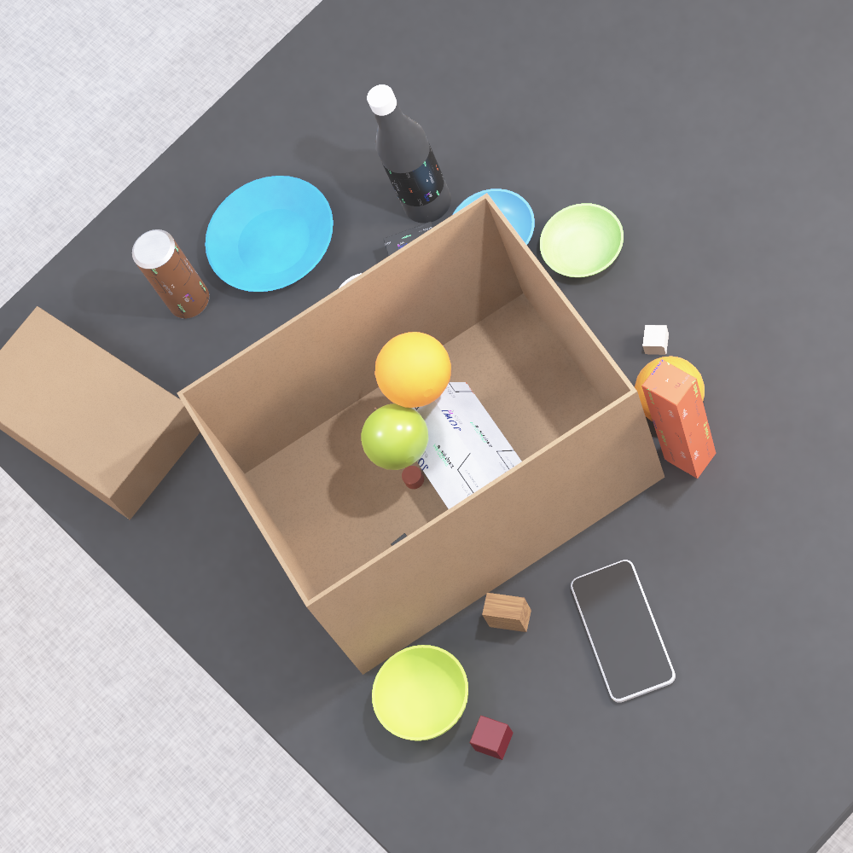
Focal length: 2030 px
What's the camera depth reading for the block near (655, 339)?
Estimated at 2.3 m.
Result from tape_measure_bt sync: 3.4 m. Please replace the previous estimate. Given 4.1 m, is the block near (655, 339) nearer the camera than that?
yes
